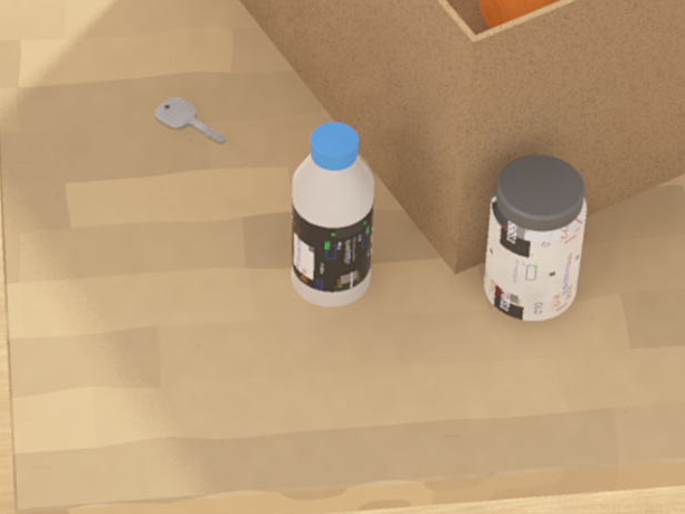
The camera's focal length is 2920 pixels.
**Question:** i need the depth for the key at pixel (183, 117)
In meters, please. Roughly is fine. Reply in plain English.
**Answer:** 2 m or so.

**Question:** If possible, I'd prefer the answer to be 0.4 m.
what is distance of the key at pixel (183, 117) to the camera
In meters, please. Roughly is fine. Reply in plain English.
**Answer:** 2 m from the camera.

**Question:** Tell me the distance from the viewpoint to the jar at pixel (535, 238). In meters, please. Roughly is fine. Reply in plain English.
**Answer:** About 1.9 m from the camera.

